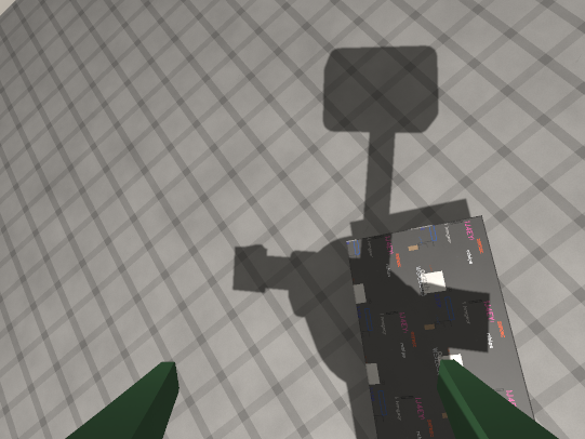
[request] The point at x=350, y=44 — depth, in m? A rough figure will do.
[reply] 0.38 meters
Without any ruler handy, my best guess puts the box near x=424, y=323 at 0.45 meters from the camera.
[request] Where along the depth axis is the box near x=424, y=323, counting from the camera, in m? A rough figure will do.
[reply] 0.24 meters
